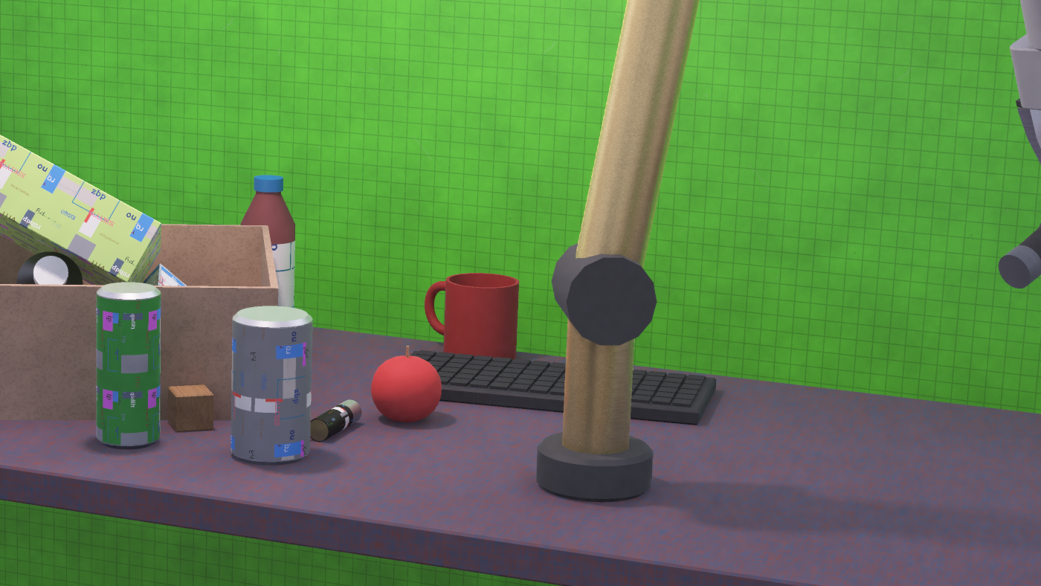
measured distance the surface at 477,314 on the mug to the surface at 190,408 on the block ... 1.2 feet
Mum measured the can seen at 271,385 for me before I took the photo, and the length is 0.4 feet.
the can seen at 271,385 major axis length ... 0.4 feet
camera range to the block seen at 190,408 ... 5.8 feet
